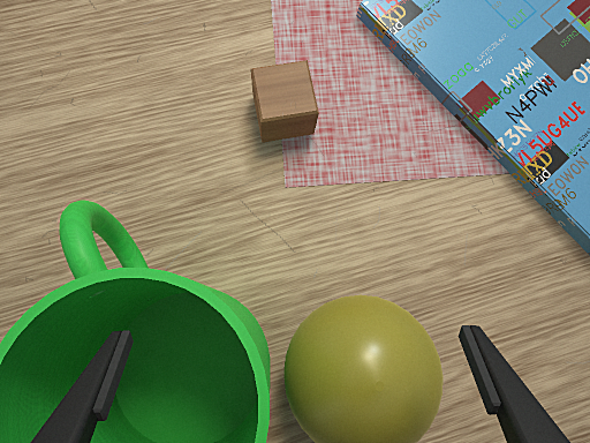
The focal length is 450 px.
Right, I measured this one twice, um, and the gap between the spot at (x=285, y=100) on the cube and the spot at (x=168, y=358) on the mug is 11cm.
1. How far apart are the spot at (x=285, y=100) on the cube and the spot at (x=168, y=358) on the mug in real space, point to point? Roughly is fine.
11cm
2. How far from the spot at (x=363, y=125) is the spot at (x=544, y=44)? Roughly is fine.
9cm
